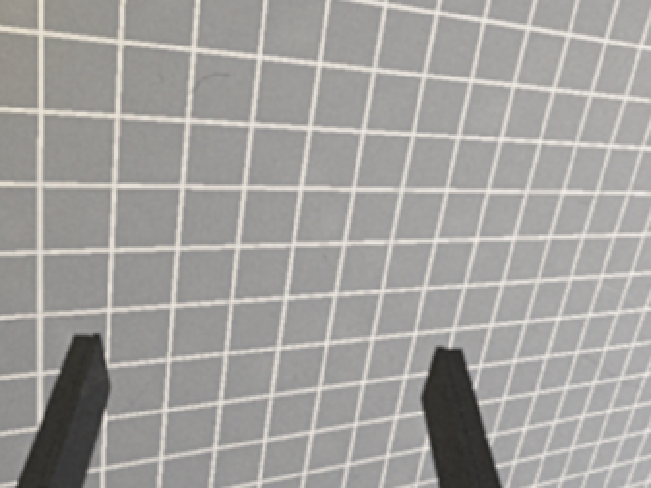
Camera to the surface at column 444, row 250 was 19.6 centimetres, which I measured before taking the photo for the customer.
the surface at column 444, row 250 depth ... 19.6 centimetres
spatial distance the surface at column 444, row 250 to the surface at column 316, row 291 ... 4.5 centimetres
